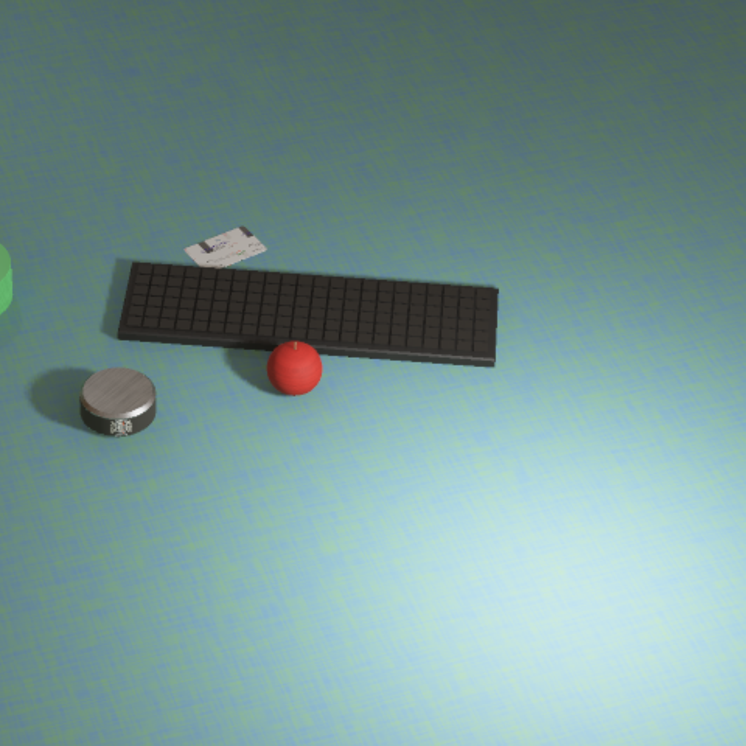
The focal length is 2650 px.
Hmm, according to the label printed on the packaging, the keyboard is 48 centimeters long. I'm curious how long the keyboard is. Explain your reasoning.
True size ≈ 48.0 cm (from the question)
There's nothing to calculate: the length is 48.0 cm.
